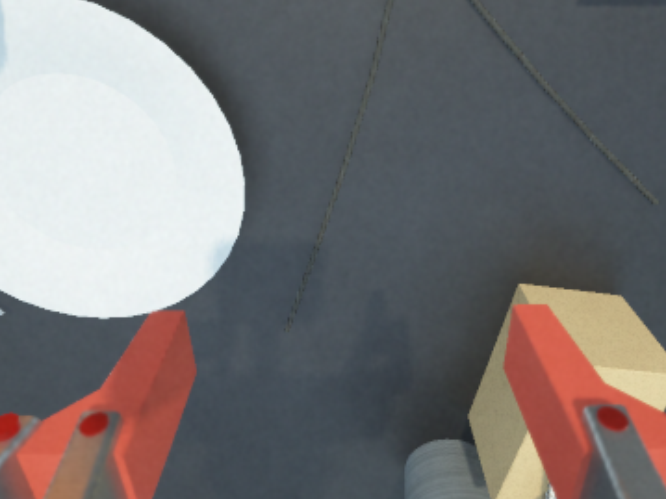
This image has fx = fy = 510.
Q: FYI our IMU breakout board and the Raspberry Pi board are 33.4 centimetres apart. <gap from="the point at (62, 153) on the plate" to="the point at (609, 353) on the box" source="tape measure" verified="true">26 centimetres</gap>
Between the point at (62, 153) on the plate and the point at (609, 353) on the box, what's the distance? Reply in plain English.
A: Based on your figure, 26 centimetres.
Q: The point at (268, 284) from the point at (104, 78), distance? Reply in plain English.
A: It comes to 12.5 centimetres.
